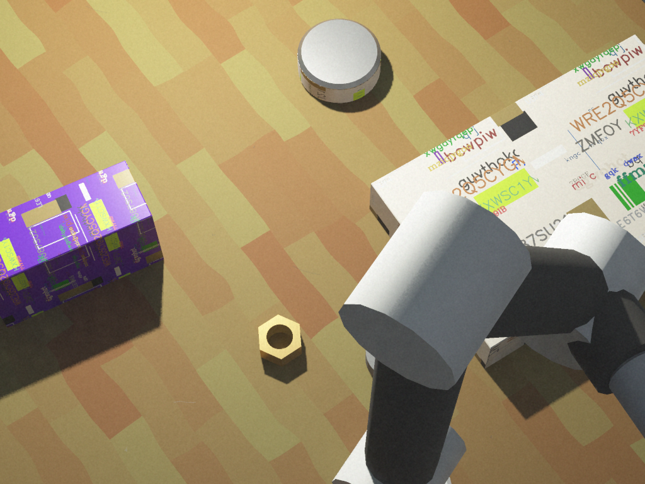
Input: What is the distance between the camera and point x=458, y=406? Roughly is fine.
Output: The distance from the camera to point x=458, y=406 is 1.3 meters.
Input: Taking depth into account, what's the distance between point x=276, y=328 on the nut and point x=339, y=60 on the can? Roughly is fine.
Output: A straight line from point x=276, y=328 on the nut to point x=339, y=60 on the can would be 0.3 meters long.
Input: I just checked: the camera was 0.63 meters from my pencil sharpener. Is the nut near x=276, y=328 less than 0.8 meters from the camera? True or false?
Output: false
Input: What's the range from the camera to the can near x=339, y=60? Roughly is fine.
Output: The camera depth at the can near x=339, y=60 is 1.4 meters.
